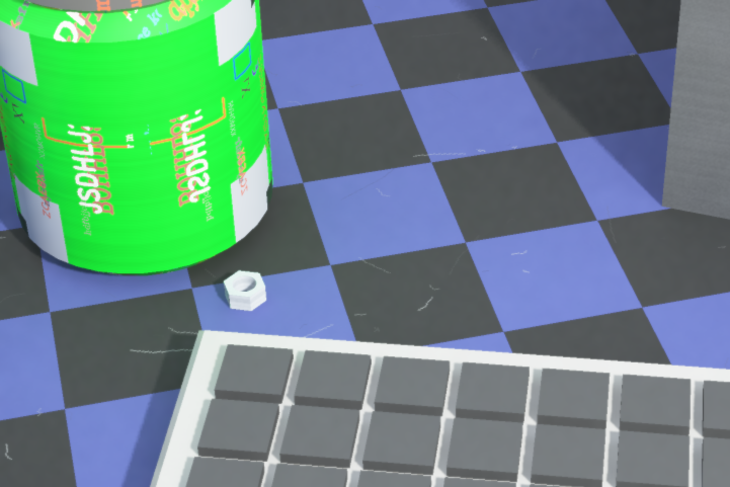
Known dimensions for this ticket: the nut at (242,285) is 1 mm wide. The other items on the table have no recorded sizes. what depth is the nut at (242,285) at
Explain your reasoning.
1 mm can't be right, so I'll go by the picture.
True span: about 1.0 cm
Edge pixels: (225, 293), (264, 289)
Span in pixels = sqrt((264 - 225)^2 + (293 - 289)^2) = 39 px
Focal length: about 1890 px
Depth = focal length * true span / span in pixels = 1890 * 1.0 / 39 = 48.5 cm
